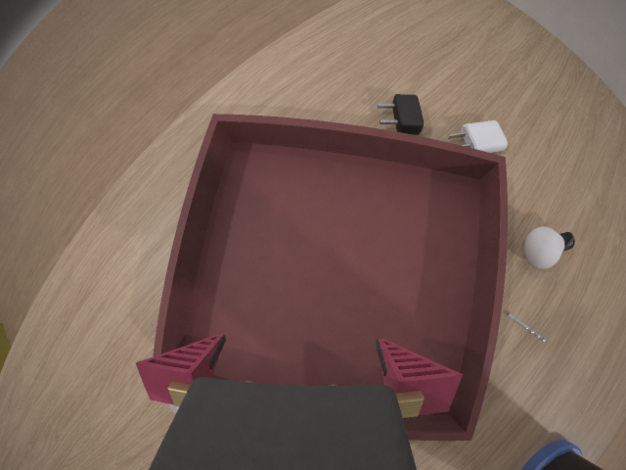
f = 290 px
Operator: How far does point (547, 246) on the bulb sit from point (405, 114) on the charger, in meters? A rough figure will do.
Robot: Straight line: 0.17 m.
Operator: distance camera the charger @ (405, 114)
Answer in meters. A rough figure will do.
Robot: Close to 0.24 m.
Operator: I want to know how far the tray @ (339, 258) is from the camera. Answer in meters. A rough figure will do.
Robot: 0.24 m or so.
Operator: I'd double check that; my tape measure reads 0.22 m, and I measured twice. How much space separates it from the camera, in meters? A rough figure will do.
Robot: I'll go with the given 0.22 m.
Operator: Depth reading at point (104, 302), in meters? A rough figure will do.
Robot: 0.23 m.
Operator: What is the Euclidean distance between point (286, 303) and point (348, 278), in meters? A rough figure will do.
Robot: Straight line: 0.05 m.
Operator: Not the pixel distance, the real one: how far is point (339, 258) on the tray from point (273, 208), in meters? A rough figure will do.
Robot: Straight line: 0.07 m.
